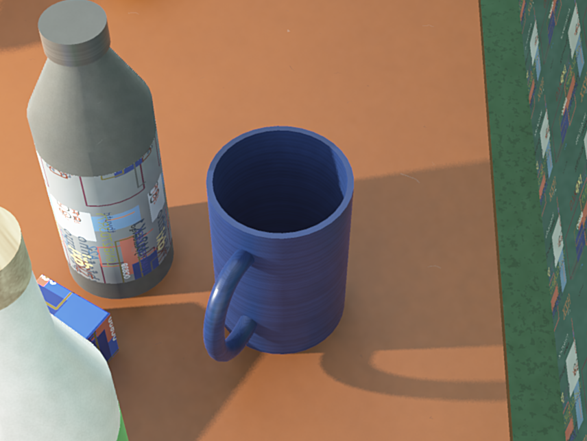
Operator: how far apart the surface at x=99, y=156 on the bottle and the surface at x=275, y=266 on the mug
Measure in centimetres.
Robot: Around 9.7 centimeters, point to point.
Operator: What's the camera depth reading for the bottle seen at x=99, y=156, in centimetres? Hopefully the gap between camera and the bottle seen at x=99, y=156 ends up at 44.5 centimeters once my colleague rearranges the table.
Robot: Looks like 48.3 centimeters.
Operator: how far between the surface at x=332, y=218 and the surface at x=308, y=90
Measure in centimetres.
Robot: My estimate is 21.2 centimeters.
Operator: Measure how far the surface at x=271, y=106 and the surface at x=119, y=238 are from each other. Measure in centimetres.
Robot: Around 17.4 centimeters.
